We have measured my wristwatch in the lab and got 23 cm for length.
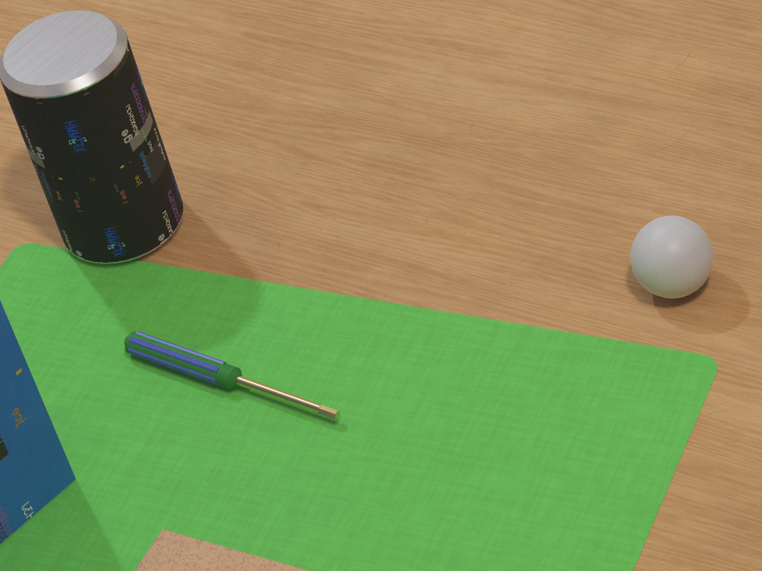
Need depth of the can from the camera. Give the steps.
Physical size ≈ 13.3 cm
Edges: (49, 15), (131, 260)
Size in the image = sqrt((131 - 49)^2 + (260 - 15)^2) = 258 px
Focal length ≈ 2430 px
Depth = focal length * physical size / size in the image = 2430 * 13.3 / 258 = 125.3 cm
